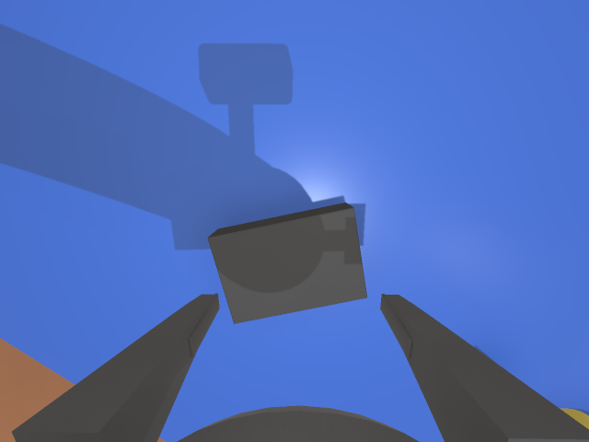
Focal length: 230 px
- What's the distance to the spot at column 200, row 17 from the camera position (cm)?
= 15.6
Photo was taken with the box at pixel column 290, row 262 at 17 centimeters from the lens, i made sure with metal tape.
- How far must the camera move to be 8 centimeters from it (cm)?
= 9
